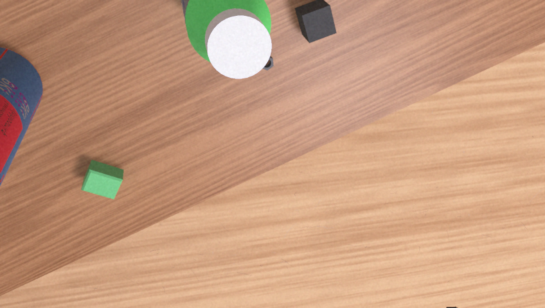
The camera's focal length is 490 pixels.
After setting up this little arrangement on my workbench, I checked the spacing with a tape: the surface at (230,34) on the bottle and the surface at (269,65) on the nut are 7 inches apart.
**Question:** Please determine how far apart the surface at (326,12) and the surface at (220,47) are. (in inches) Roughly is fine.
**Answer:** 7

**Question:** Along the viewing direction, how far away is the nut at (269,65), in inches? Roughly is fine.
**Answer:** 18

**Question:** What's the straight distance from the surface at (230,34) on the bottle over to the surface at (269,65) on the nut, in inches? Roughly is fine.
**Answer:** 7

